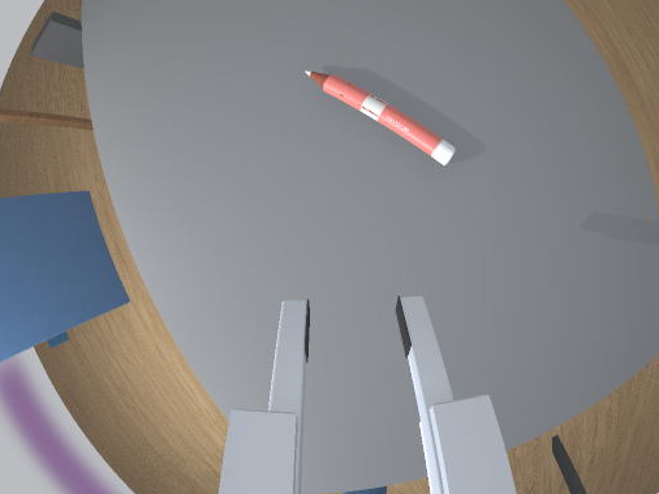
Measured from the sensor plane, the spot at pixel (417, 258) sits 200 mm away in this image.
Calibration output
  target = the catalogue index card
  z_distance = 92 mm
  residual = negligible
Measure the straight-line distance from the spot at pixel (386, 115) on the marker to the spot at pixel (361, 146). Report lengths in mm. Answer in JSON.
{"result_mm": 30}
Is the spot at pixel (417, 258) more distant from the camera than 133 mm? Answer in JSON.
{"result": true}
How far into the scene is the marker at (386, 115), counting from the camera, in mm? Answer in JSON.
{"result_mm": 173}
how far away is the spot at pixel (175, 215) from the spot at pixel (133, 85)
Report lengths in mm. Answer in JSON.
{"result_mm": 170}
